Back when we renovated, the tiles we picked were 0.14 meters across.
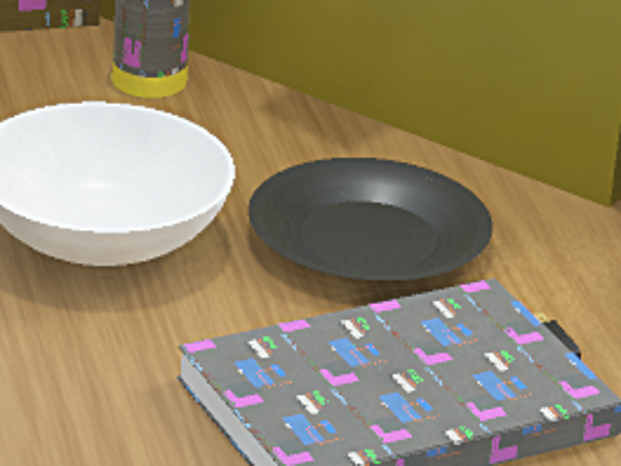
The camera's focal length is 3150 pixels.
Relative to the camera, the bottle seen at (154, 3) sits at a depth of 2.03 meters.
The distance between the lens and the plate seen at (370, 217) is 1.94 meters.
